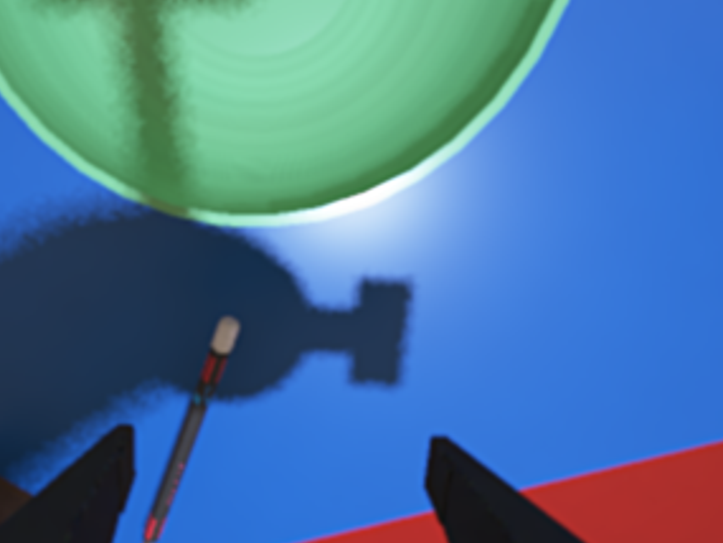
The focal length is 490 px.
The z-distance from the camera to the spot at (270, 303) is 19.6cm.
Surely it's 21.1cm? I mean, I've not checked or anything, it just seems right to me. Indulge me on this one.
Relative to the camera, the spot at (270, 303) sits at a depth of 19.6cm.
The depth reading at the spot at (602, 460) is 24.8cm.
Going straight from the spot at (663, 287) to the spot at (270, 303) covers 15.2cm.
